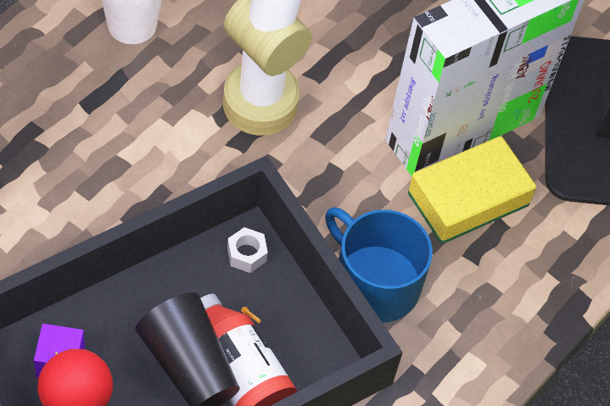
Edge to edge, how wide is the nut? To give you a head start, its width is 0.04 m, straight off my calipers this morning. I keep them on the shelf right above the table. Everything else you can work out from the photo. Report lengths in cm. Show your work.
Actual size = 4.0 cm (from the question)
No estimate is needed, so the answer is 4.0 cm.
